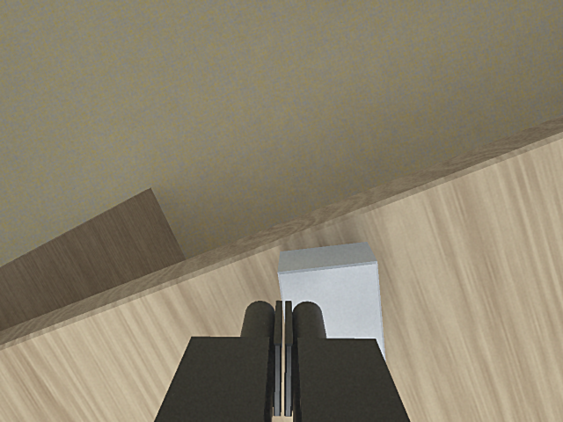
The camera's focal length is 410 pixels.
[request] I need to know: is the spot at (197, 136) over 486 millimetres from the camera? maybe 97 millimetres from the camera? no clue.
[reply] yes
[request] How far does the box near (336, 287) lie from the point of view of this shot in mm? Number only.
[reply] 154
